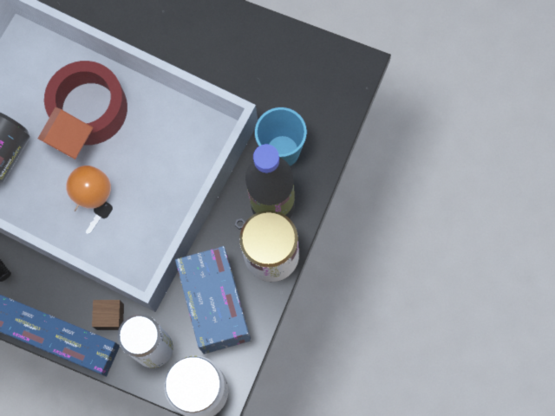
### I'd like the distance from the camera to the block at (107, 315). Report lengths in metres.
Its depth is about 1.48 m.

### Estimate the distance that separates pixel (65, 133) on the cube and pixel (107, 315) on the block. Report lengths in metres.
Straight line: 0.25 m.

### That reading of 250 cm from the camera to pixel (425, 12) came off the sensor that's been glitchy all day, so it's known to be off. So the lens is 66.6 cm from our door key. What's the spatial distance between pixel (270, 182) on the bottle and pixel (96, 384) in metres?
About 0.89 m, straight-line.

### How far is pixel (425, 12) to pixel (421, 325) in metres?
Around 0.64 m, point to point.

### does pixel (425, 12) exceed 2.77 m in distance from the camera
nope

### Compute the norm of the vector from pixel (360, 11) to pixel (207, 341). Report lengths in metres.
I get 1.05 m.

